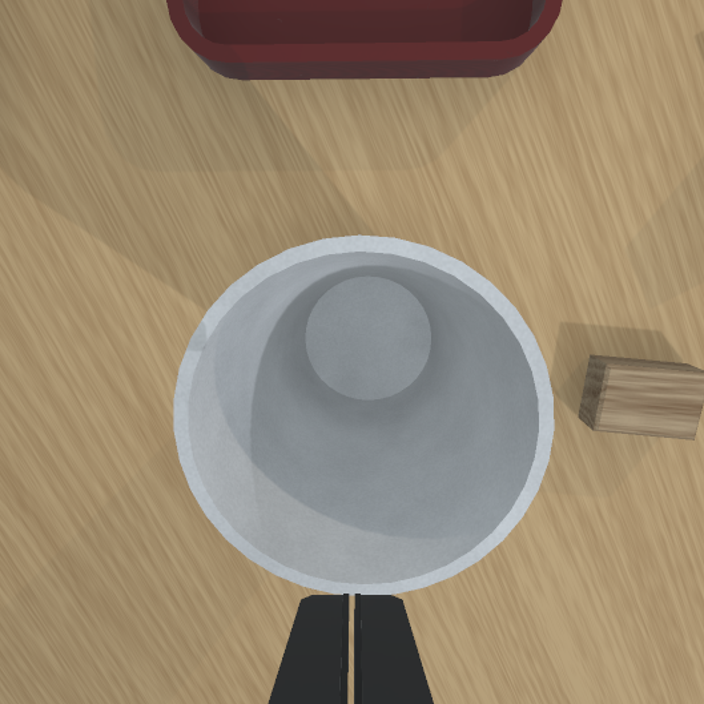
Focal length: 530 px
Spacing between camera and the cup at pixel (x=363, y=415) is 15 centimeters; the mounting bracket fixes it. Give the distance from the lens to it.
The depth is 15 centimeters.
